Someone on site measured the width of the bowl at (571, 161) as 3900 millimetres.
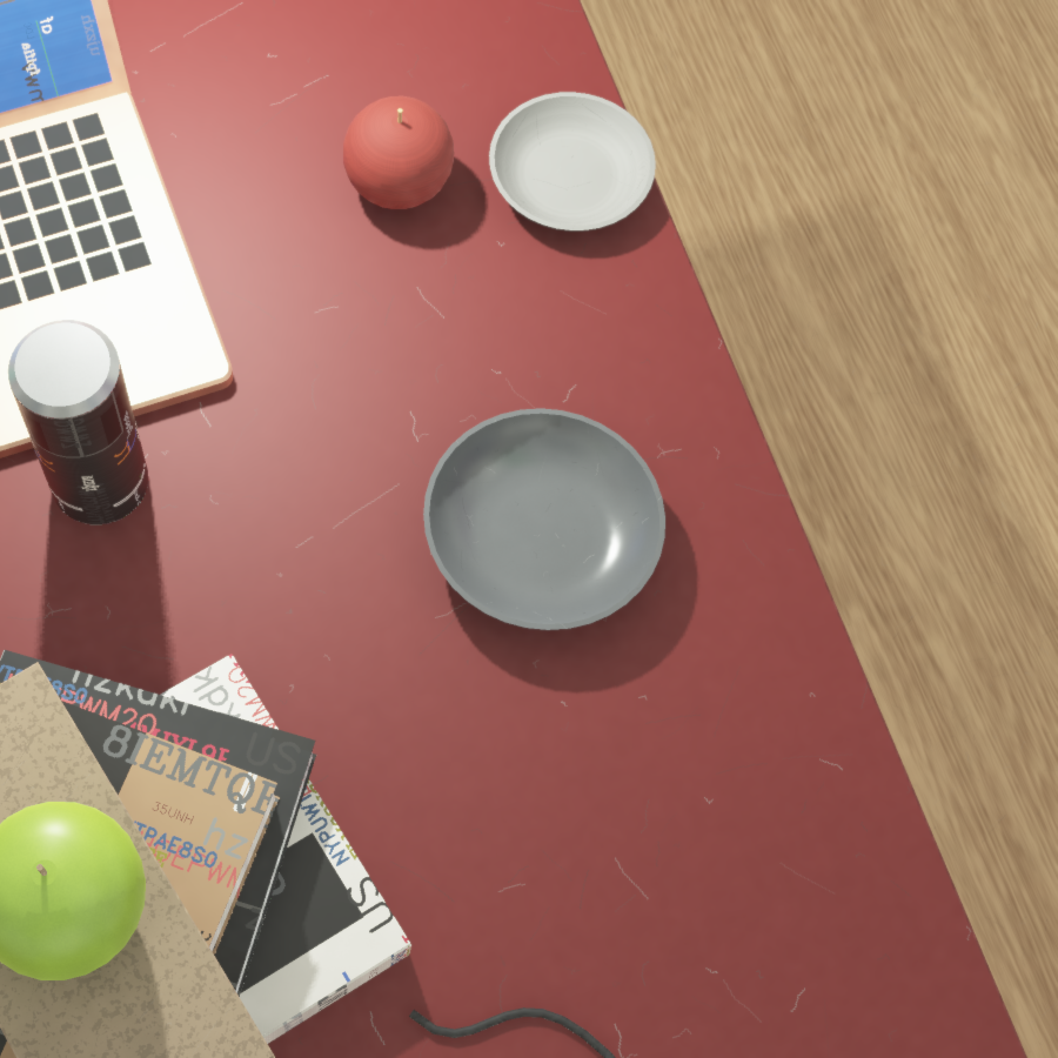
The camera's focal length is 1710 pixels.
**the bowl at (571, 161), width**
I think there's been a mix-up: it looks like 96 millimetres, not 3900 millimetres.

